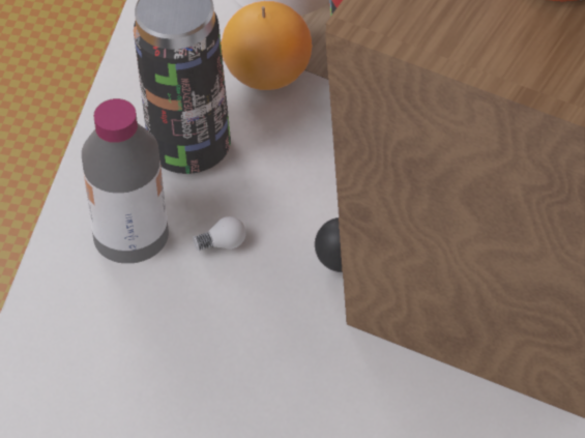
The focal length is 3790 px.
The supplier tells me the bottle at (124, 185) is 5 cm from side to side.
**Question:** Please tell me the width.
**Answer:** 5 cm

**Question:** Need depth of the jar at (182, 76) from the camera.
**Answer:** 249 cm

